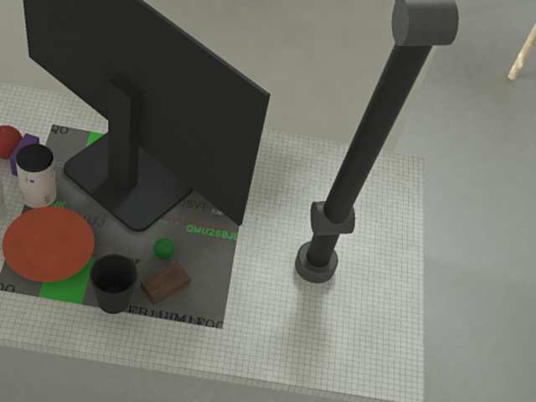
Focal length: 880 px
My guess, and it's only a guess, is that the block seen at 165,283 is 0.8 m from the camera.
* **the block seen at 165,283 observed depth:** 1.58 m
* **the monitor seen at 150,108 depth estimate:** 1.51 m
